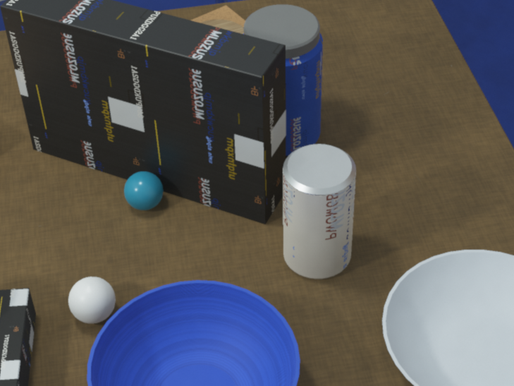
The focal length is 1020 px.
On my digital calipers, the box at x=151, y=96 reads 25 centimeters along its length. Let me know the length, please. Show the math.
Real size = 25.0 cm, as given
So the length is 25.0 cm.
